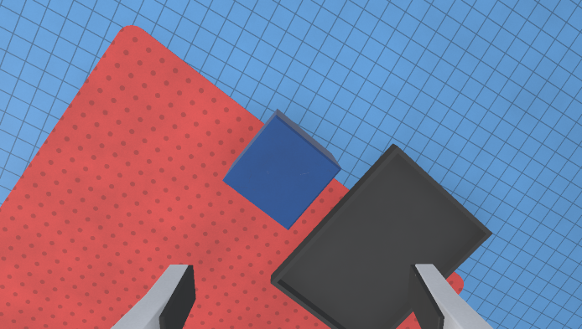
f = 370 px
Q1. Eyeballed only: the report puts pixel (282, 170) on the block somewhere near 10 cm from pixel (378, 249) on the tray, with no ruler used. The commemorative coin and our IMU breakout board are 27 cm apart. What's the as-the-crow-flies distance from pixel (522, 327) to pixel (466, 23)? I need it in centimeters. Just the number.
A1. 27

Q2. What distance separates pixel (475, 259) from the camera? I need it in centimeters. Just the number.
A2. 31

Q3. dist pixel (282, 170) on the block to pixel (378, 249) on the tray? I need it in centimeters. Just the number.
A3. 12

